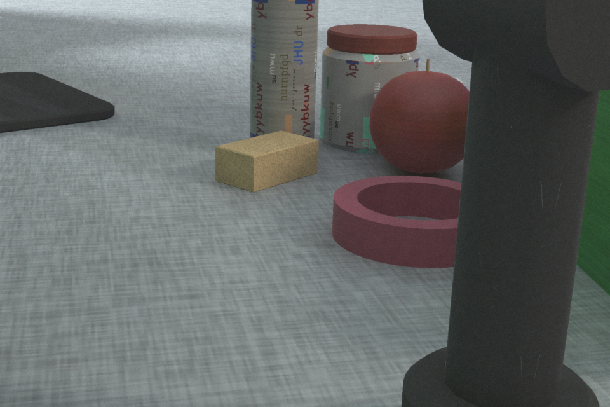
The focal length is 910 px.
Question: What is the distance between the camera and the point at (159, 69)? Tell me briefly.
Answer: The depth is 109.7cm.

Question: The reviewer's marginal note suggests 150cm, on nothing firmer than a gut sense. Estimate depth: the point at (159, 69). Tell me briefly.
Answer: Depth: 109.7cm.

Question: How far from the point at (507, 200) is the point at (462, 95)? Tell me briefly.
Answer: ~39.9cm

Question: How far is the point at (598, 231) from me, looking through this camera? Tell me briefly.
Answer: Its depth is about 51cm.

